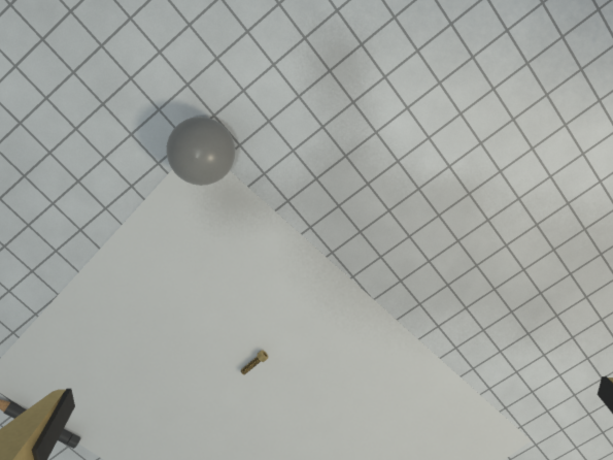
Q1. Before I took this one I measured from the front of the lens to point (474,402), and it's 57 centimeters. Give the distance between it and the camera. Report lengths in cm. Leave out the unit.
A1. 57

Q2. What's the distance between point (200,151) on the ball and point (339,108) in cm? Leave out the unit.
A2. 12.5

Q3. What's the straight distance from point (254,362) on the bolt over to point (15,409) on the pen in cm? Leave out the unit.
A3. 25

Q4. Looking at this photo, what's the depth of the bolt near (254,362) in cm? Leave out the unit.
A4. 53.3

